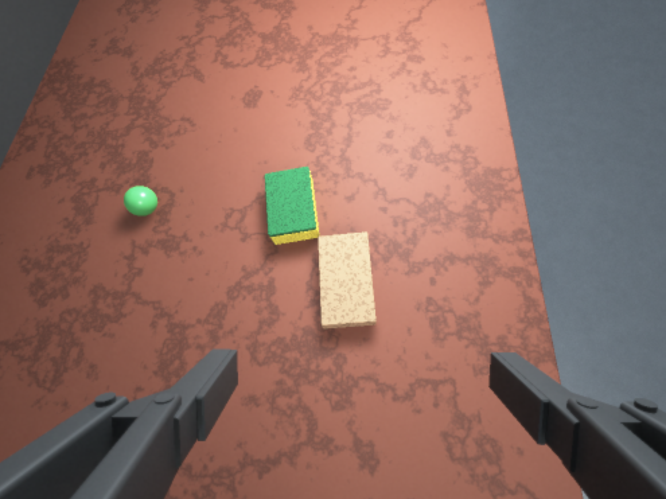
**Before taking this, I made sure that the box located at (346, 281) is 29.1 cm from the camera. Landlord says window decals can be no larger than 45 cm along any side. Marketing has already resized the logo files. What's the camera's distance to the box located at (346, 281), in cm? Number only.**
29.1

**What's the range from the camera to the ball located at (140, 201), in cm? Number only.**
33.6

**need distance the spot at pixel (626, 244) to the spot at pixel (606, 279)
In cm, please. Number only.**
13.1

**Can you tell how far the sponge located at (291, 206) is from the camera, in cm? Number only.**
31.8

